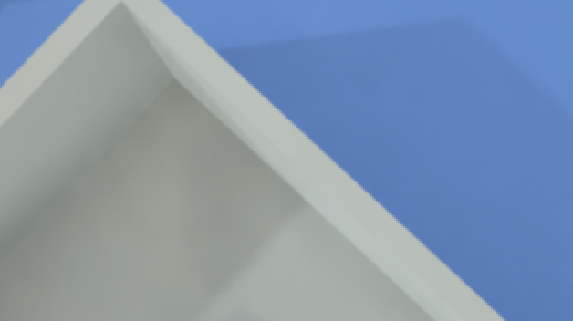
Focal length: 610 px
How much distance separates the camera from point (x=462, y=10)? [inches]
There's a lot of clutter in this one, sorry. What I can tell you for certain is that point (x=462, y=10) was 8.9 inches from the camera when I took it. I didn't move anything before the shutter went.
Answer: 8.9 inches
